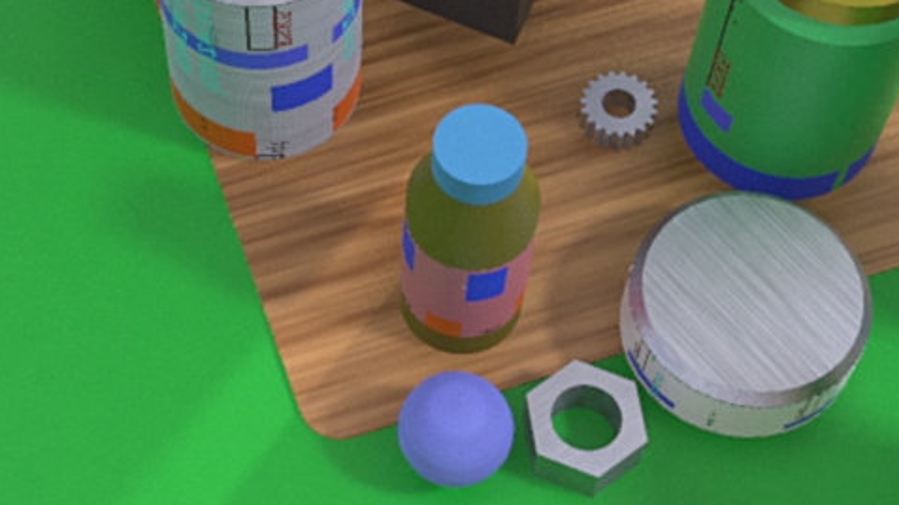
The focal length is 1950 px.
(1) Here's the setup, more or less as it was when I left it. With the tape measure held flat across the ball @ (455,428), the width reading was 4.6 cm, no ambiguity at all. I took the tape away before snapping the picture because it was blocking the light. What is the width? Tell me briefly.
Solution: 4.6 cm
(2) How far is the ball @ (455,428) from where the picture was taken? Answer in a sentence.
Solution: The camera is 77 cm from the ball @ (455,428).
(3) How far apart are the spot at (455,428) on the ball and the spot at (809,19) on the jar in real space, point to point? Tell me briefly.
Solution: Straight line: 21.1 cm.
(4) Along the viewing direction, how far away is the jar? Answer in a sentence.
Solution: That's 75.7 cm.
